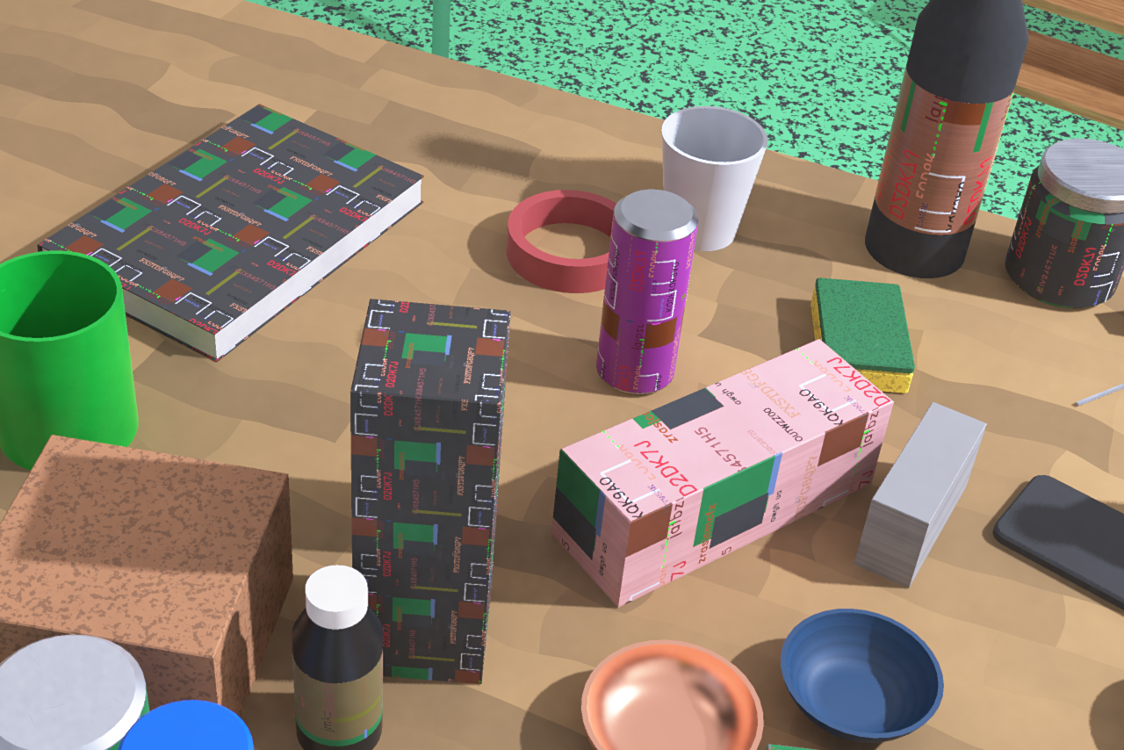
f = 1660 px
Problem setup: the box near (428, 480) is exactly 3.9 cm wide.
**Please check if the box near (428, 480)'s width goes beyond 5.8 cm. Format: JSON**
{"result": false}

